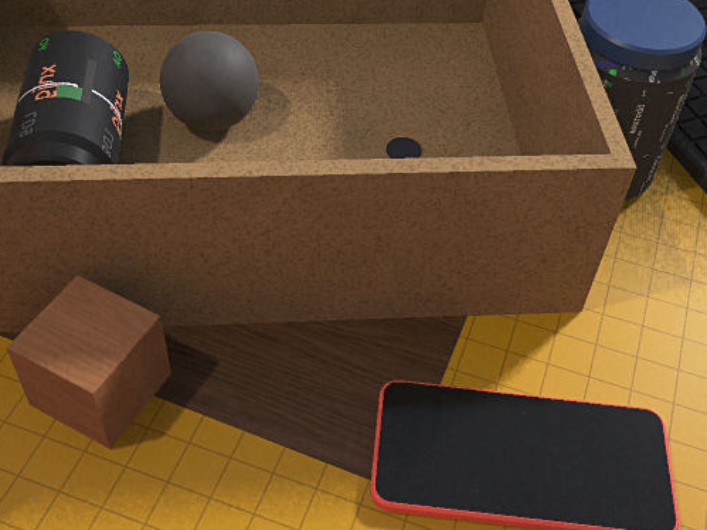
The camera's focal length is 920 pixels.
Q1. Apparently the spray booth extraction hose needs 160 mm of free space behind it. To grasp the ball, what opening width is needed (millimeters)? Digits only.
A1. 64

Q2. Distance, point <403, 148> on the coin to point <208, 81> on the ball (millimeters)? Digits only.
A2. 140

